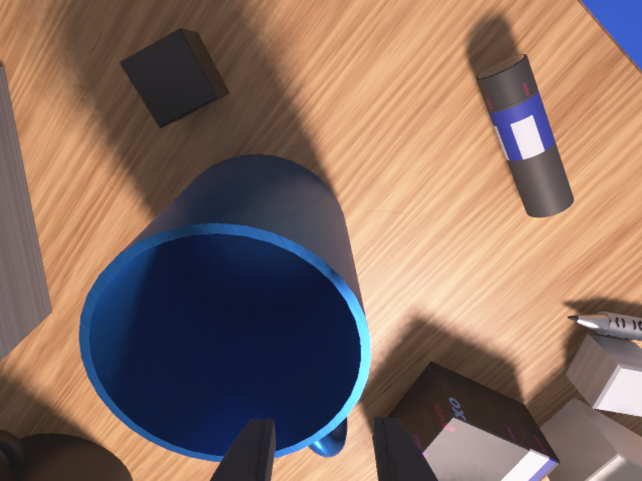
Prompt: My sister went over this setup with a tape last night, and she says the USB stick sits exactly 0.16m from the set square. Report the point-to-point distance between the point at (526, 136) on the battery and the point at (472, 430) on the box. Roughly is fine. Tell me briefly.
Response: Around 0.14m.

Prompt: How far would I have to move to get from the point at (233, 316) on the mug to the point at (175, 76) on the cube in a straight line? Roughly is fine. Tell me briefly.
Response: Around 0.12m, point to point.

